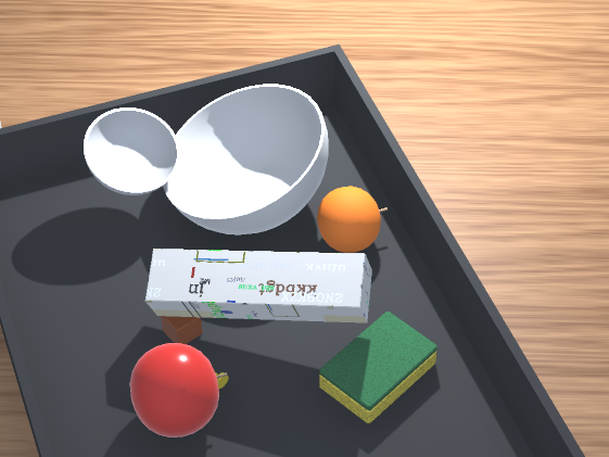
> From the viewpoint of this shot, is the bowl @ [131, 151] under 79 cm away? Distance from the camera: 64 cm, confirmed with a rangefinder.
Yes.
